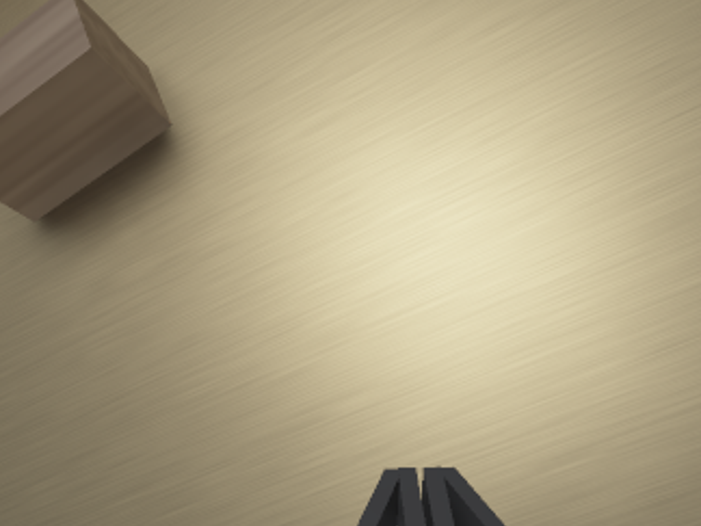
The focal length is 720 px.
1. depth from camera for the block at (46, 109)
about 158 millimeters
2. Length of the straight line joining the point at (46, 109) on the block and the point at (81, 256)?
about 34 millimeters
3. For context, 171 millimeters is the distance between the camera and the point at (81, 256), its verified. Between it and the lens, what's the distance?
171 millimeters
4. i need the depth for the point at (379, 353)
about 133 millimeters
